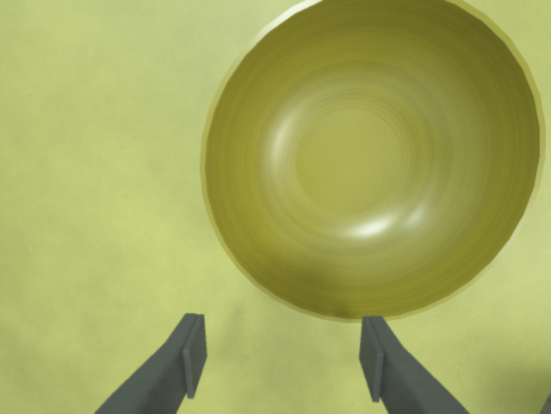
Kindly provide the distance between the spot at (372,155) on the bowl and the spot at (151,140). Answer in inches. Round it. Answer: 6 inches
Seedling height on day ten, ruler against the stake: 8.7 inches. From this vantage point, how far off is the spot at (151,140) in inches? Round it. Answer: 9 inches
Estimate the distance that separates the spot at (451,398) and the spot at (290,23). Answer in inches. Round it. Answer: 7 inches
